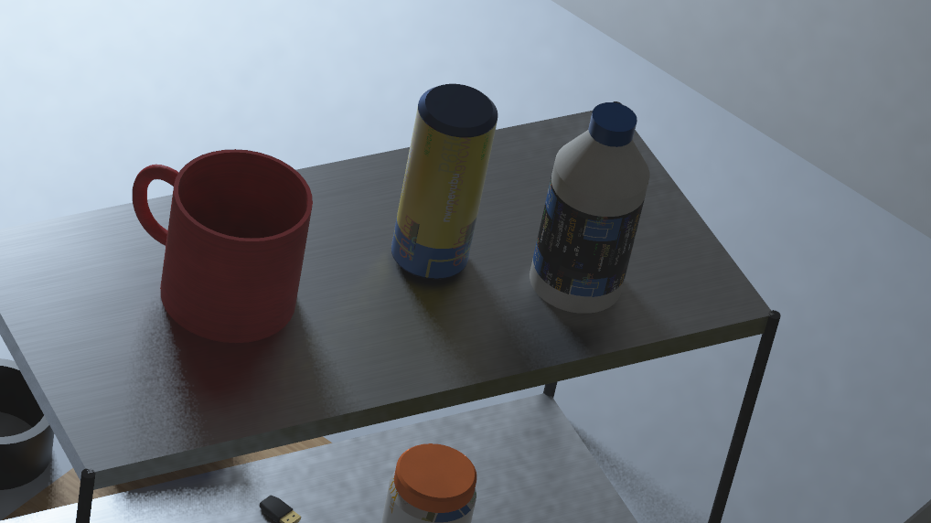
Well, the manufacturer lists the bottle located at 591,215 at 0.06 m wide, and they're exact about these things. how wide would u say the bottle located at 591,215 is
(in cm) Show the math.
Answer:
True size ≈ 6.0 cm, as given
There's nothing to calculate: the width is 6.0 cm.
